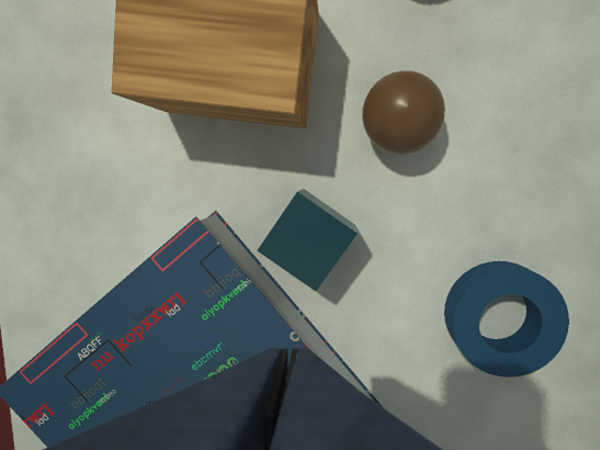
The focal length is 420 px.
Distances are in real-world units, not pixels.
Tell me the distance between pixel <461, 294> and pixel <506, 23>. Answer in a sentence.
It comes to 14.2 cm.
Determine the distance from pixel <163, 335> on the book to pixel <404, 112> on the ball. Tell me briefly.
Straight line: 16 cm.
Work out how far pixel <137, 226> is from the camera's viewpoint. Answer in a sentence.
Pixel <137, 226> sits about 24.7 cm away.
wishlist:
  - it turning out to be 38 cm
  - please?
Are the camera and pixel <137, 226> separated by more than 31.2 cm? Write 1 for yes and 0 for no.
0
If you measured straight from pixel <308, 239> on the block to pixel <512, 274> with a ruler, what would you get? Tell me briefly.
About 10.6 cm.
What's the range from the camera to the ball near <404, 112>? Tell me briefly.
18.7 cm, roughly.
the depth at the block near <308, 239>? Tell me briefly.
Close to 20.3 cm.
